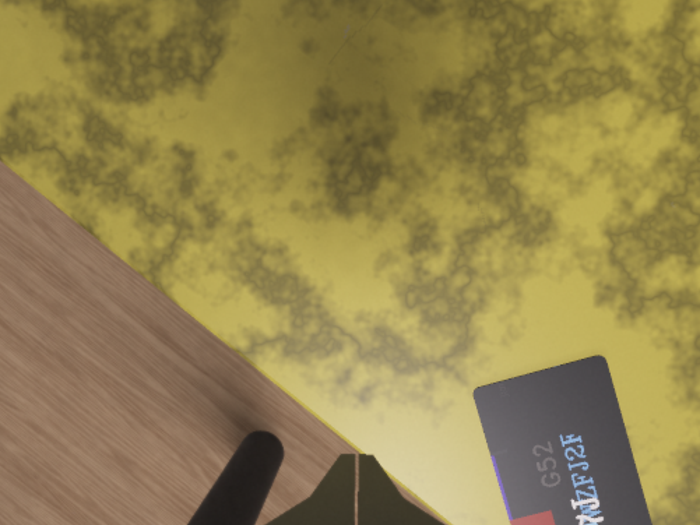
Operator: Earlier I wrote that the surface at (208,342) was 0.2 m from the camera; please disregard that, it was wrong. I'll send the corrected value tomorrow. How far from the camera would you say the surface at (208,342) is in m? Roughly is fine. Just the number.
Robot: 1.09
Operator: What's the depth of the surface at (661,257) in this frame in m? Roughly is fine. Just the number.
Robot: 0.21
